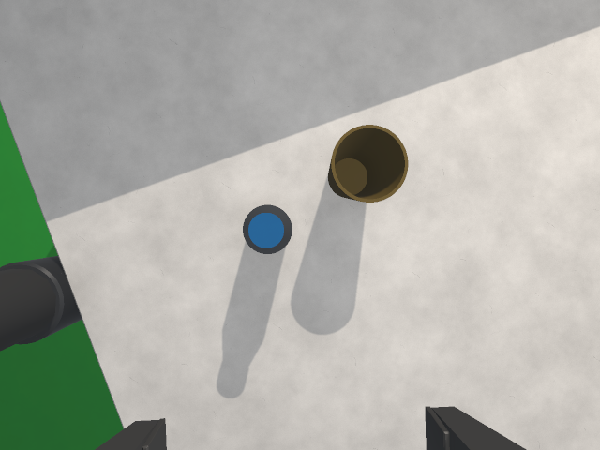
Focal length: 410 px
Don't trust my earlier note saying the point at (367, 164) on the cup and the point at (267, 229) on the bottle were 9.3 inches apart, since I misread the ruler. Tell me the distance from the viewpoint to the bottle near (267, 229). It's about 13.7 inches away.
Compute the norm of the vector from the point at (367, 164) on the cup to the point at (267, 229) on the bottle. It's about 6.9 inches.
